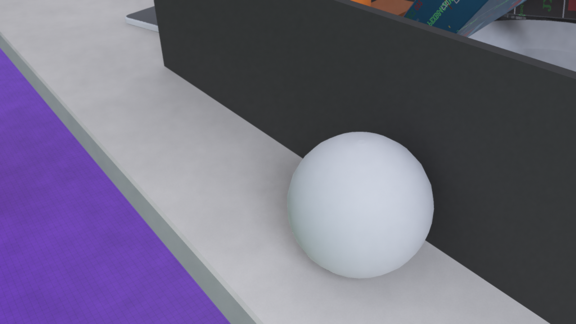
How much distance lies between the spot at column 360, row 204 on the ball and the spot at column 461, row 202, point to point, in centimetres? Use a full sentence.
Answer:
Measured point to point, the spot at column 360, row 204 on the ball and the spot at column 461, row 202 are 6.6 cm apart.
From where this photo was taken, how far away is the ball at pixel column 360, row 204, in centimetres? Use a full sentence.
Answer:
In camera coordinates, the ball at pixel column 360, row 204 has a depth of 24.8 cm.
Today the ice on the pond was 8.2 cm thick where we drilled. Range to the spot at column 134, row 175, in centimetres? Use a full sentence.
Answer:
The depth of the spot at column 134, row 175 is 38.3 cm.
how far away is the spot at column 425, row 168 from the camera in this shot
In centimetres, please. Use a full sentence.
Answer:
In camera coordinates, the spot at column 425, row 168 has a depth of 29.6 cm.
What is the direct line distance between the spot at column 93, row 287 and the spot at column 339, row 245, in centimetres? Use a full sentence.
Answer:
Taking depth into account, the spot at column 93, row 287 and the spot at column 339, row 245 are 104.5 cm apart.
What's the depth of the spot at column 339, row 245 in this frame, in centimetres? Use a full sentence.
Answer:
The spot at column 339, row 245 has a depth from the camera of 25.4 cm.
